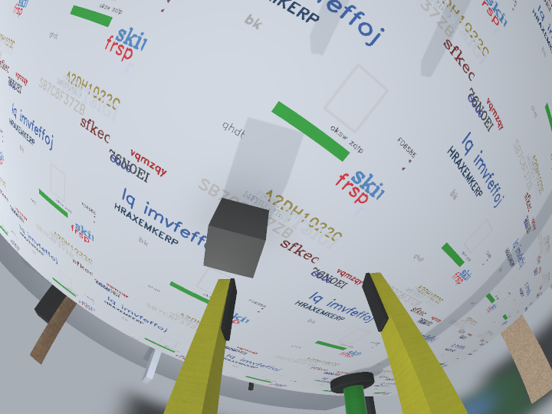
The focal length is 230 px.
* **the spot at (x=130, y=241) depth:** 0.188 m
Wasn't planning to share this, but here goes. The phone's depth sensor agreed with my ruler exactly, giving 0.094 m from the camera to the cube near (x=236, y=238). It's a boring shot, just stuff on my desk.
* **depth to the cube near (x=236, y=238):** 0.094 m
